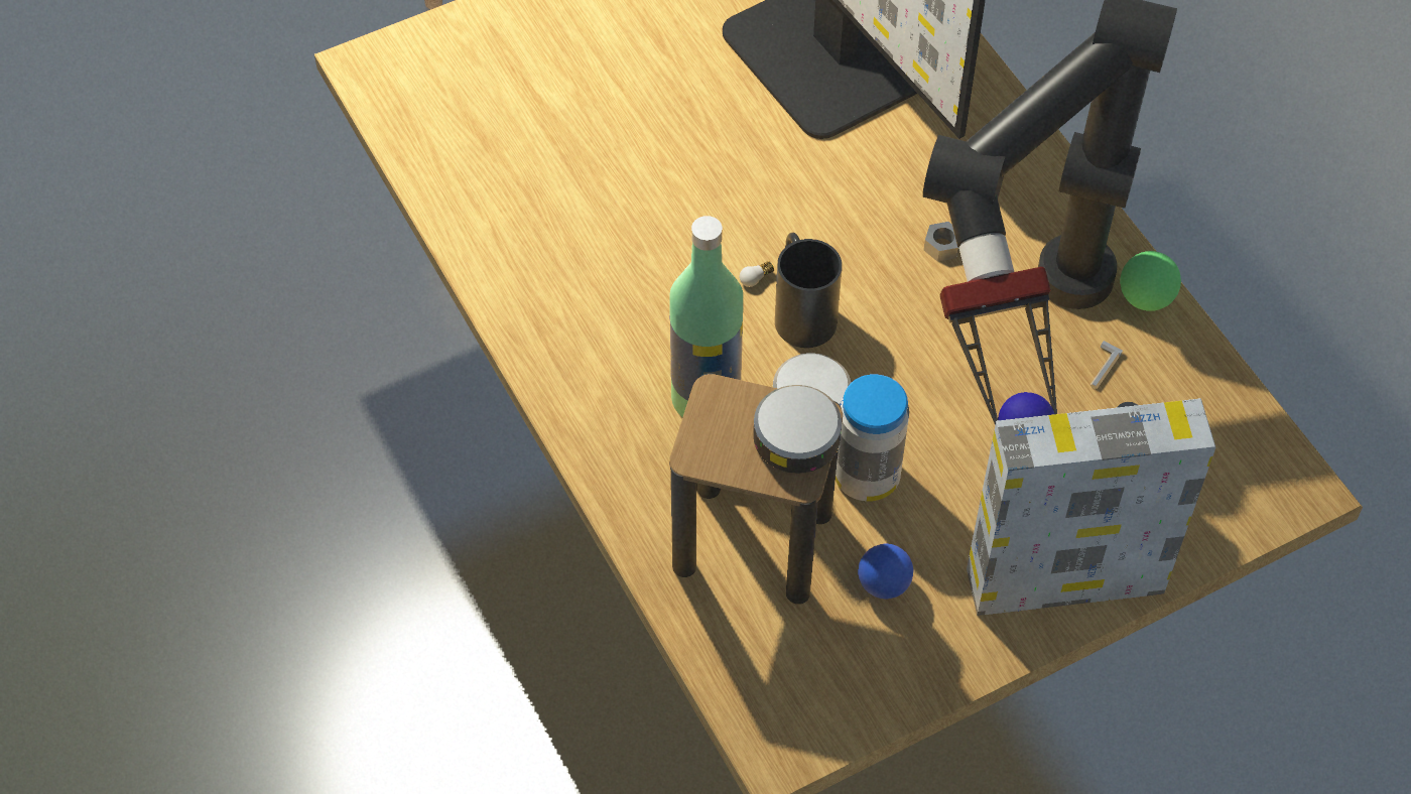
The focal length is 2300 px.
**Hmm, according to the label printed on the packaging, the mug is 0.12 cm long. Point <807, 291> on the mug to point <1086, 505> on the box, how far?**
roughly 0.42 metres

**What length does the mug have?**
0.12 cm can't be right. It looks like about 0.12 metres.

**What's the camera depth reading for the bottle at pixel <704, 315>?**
roughly 2.34 metres

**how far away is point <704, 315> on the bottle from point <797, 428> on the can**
roughly 0.19 metres

